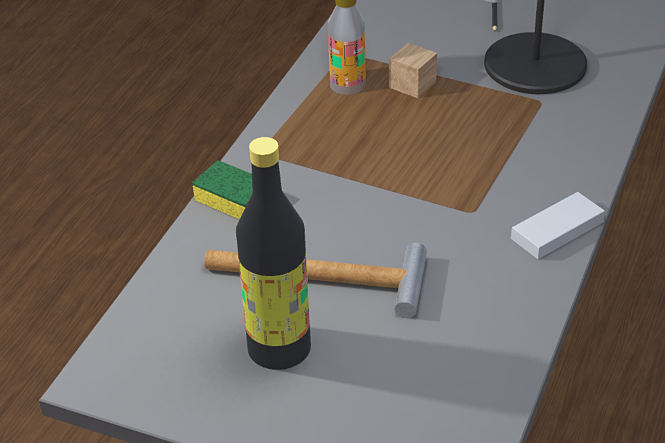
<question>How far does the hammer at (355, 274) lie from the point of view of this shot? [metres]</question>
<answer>roughly 1.63 metres</answer>
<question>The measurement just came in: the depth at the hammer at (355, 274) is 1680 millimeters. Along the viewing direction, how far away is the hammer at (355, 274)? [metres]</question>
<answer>1.68 metres</answer>
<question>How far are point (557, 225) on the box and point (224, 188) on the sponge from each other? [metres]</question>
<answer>roughly 0.45 metres</answer>
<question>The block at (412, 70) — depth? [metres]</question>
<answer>roughly 1.98 metres</answer>
